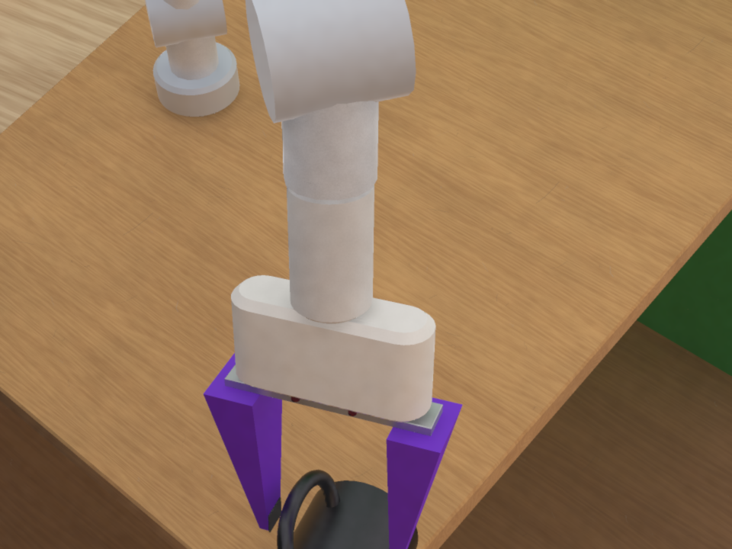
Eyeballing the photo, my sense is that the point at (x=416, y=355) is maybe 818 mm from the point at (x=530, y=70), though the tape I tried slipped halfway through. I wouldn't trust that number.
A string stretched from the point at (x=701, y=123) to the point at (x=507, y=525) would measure 870 mm.
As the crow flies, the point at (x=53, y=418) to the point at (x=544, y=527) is 1048 mm.
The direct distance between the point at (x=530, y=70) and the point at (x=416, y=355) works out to 602 mm.
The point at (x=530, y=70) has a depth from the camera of 1131 mm.
